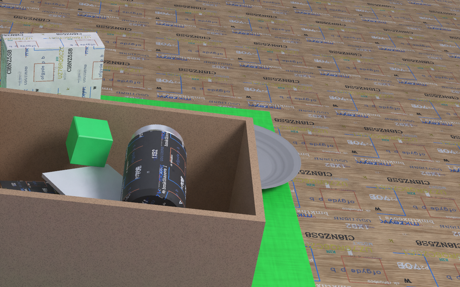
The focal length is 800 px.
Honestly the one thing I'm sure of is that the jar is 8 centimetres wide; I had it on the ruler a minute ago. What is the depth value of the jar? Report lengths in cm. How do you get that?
Actual size = 8.0 cm (as stated)
Endpoints: (124, 161), (186, 167)
Size in pixels = sqrt((186 - 124)**2 + (167 - 161)**2) = 62 px
Depth = focal length * actual size / size in pixels = 800 * 8.0 / 62 = 103.2 cm
